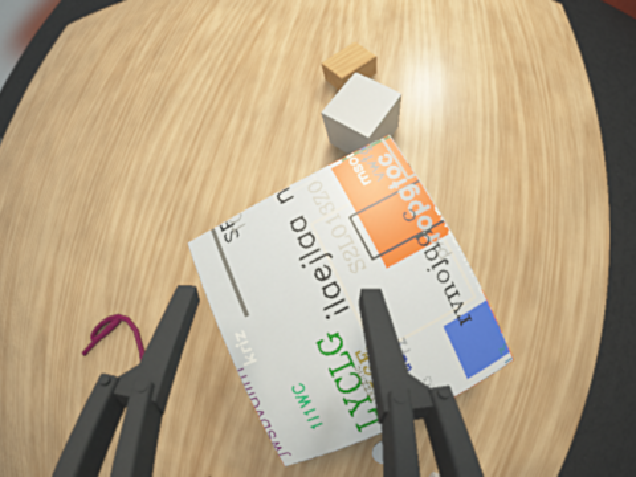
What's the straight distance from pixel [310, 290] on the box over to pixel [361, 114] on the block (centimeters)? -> 13.1 centimeters
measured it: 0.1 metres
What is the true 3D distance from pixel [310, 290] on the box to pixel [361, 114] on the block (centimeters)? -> 10 centimeters
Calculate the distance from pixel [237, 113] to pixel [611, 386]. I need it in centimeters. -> 112.1 centimeters
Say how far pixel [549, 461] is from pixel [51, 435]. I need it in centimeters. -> 43.4 centimeters
